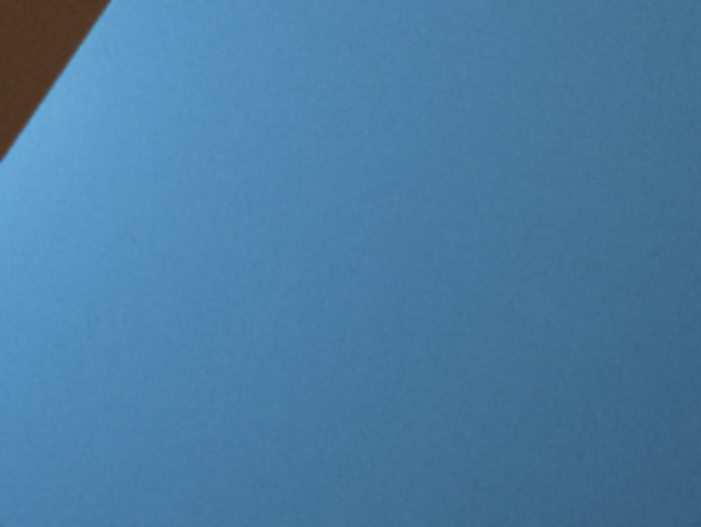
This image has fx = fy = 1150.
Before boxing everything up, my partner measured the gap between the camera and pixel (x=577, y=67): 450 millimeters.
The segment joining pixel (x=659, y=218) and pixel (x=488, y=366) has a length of 91 millimeters.
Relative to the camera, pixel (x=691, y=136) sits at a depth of 445 millimeters.
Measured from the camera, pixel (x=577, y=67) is 450 millimeters away.
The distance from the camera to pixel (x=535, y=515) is 459 millimeters.
